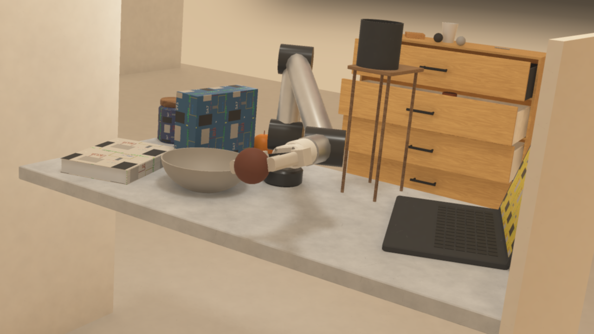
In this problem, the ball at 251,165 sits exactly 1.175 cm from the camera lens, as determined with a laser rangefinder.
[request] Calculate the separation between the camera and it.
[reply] Roughly 1.175 meters. The 1.175 cm figure must have the wrong number or unit.
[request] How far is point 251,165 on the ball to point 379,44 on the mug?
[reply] 0.522 meters
